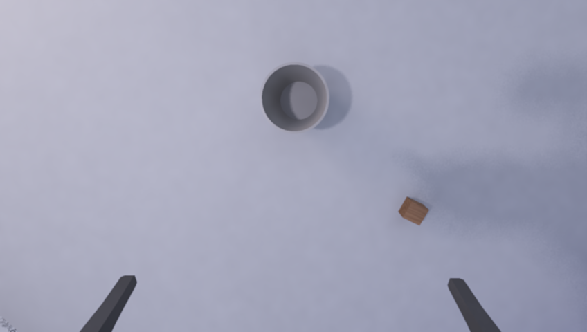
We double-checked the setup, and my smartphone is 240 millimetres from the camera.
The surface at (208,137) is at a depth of 465 millimetres.
